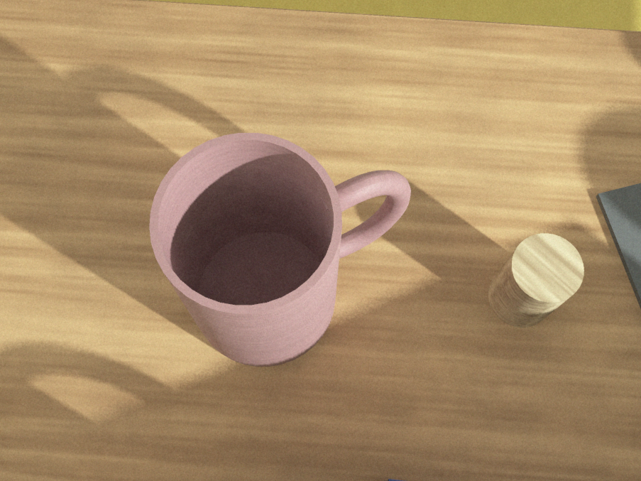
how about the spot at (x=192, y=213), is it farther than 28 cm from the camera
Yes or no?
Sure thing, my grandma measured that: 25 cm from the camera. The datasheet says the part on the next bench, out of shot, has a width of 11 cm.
no

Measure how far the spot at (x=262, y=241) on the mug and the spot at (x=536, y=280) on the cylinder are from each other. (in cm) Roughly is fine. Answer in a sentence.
It comes to 10 cm.

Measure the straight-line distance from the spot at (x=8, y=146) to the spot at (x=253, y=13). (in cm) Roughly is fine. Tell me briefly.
Straight line: 11 cm.

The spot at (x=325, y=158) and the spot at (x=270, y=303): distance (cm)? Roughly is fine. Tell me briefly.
Straight line: 11 cm.

